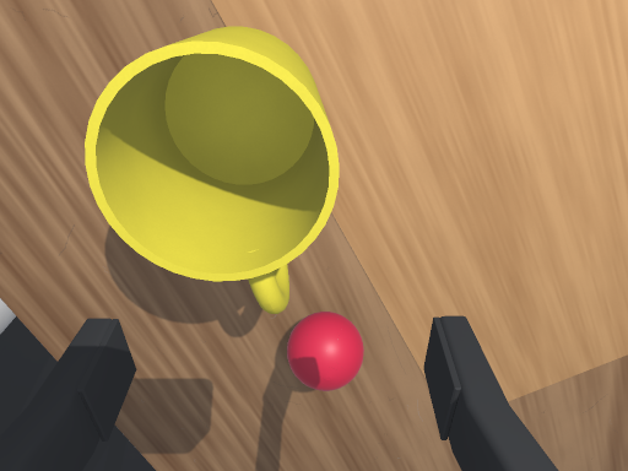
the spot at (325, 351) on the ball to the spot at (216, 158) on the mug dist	4 inches
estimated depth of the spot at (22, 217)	9 inches
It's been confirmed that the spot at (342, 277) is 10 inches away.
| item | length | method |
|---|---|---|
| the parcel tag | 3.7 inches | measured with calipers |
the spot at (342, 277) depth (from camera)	10 inches
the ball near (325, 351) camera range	9 inches
